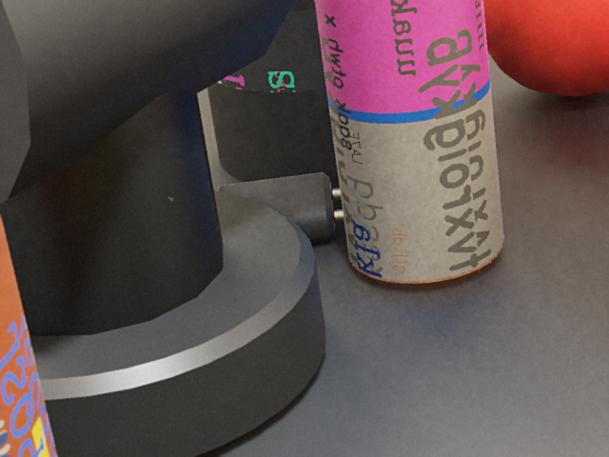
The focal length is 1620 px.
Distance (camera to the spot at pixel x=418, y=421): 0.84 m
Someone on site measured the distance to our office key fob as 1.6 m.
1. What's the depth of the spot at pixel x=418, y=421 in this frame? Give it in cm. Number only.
84
